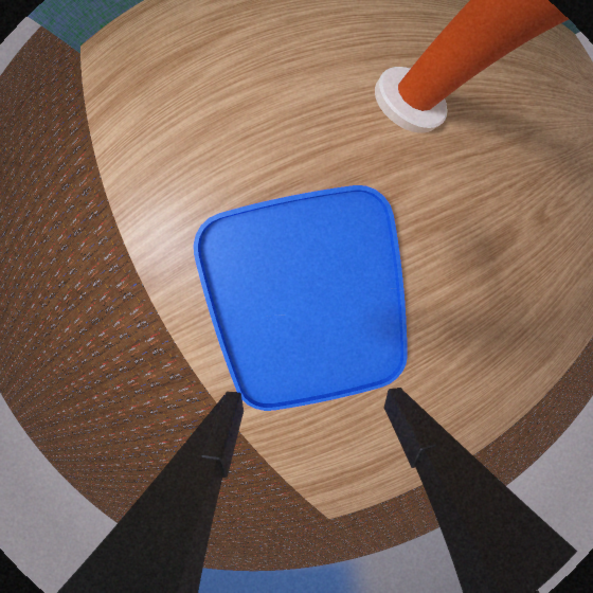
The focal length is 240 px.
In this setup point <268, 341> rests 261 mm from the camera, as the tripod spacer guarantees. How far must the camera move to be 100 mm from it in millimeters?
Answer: 161
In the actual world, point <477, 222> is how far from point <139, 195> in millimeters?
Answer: 410
